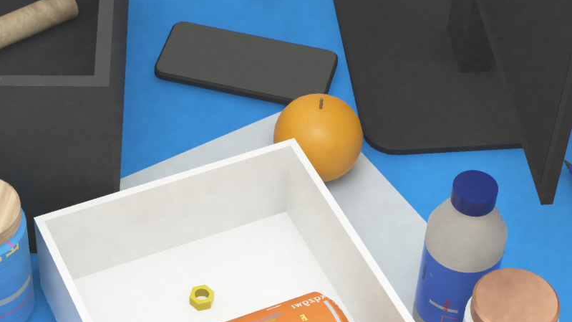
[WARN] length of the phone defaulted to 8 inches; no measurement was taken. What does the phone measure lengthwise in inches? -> About 6 inches, I think.
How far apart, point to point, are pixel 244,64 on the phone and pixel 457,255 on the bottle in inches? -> That's roughly 13 inches.
